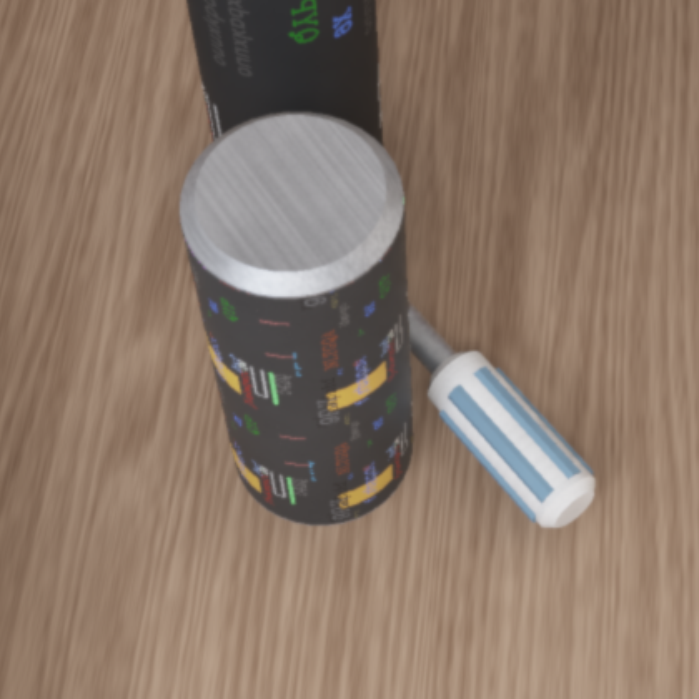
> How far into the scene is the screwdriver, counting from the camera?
The scene depth at the screwdriver is 52 cm.
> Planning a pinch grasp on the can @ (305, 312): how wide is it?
In reality, the can @ (305, 312) is 5.1 cm wide.
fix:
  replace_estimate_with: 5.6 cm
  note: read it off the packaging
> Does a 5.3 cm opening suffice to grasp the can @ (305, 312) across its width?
Nope
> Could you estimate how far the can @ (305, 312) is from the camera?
The scene depth at the can @ (305, 312) is 45.9 cm.
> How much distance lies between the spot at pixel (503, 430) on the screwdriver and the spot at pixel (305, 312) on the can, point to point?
Between the spot at pixel (503, 430) on the screwdriver and the spot at pixel (305, 312) on the can, the distance is 12.6 cm.
